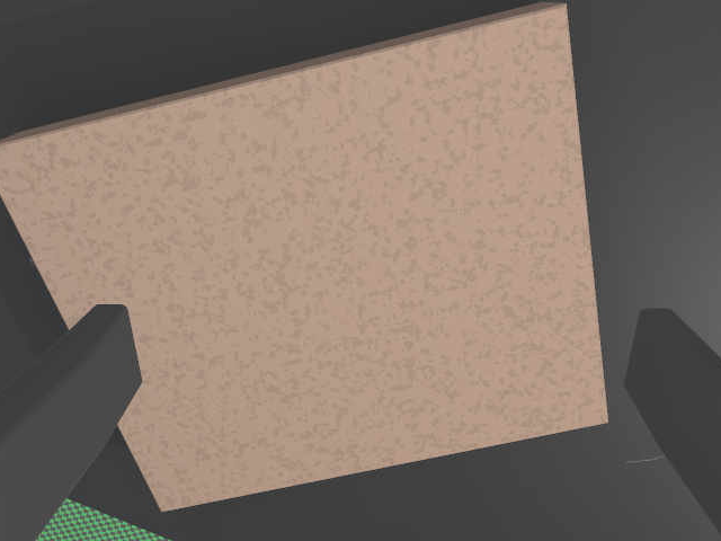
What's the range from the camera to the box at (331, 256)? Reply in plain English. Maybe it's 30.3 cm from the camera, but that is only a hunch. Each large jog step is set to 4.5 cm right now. Close to 22.8 cm.
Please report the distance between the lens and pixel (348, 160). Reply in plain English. Estimated at 21.3 cm.
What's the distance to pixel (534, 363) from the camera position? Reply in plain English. Looks like 24.6 cm.
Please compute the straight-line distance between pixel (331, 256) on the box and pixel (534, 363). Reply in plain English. 9.3 cm
